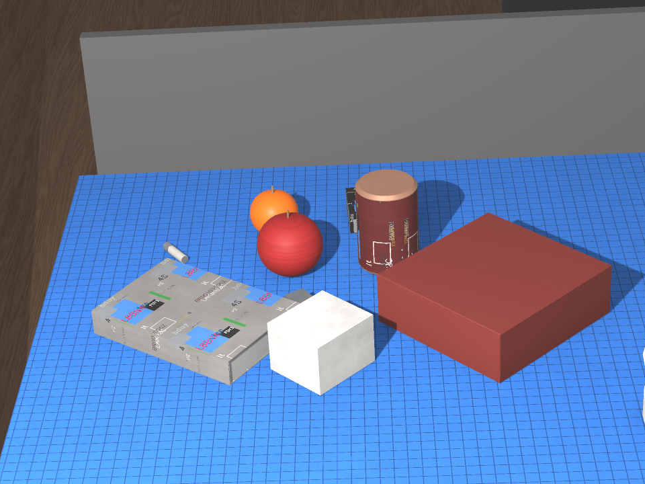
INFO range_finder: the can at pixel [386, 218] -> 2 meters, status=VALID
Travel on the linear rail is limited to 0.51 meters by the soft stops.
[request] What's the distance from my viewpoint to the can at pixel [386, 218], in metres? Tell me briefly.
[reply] In camera coordinates, the can at pixel [386, 218] has a depth of 2 meters.
